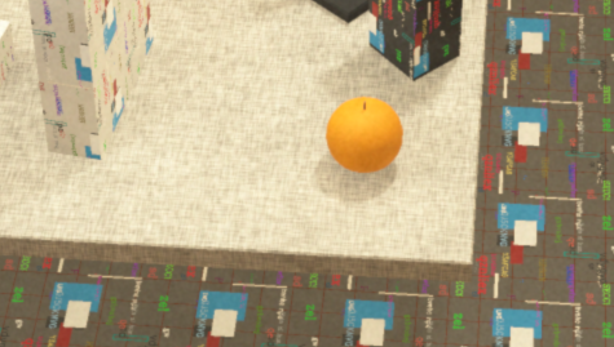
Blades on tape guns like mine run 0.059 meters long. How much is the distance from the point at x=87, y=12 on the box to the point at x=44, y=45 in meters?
Approx. 0.07 meters
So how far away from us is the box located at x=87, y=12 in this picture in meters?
Approx. 2.21 meters
